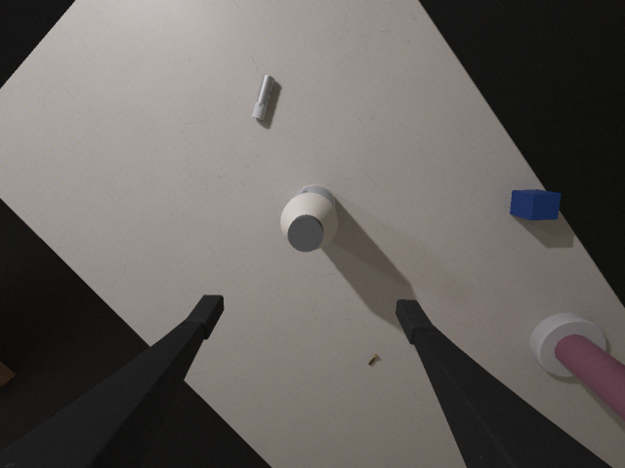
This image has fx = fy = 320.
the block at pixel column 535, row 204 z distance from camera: 36.4 centimeters
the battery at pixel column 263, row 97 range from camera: 38 centimeters
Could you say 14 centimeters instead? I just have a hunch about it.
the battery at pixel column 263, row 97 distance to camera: 38 centimeters
